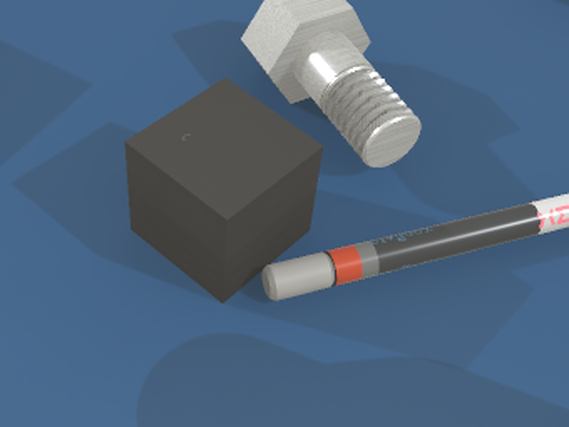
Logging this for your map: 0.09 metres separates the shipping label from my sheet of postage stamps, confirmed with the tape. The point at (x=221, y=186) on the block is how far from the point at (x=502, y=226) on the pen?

About 0.065 metres.

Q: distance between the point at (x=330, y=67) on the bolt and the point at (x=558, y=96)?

It's about 0.068 metres.

